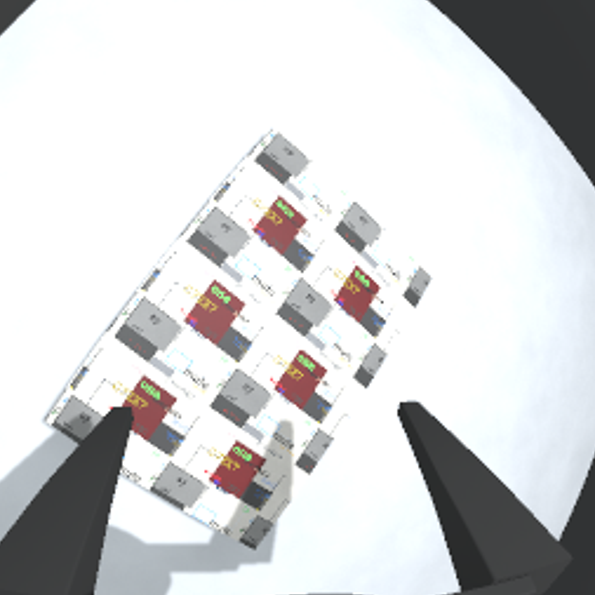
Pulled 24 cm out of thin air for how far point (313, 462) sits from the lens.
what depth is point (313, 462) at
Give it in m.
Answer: 0.271 meters.
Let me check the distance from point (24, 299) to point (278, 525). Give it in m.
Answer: 0.223 meters.
